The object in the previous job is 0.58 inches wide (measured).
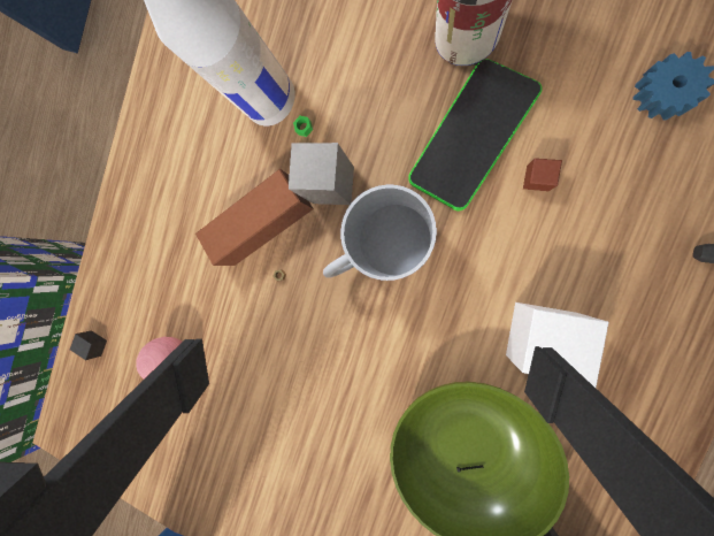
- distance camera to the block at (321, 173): 11.6 inches
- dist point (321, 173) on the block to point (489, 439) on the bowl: 12.8 inches
